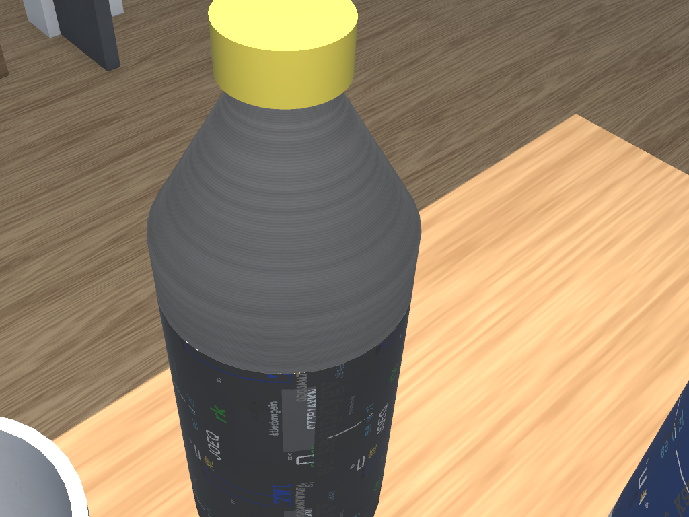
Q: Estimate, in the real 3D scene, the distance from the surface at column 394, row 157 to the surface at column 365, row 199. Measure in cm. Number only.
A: 146
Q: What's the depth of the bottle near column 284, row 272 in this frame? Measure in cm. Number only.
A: 17
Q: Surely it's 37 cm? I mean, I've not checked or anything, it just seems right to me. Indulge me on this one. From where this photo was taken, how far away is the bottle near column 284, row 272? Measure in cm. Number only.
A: 17
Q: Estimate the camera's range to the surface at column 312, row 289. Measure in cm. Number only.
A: 17
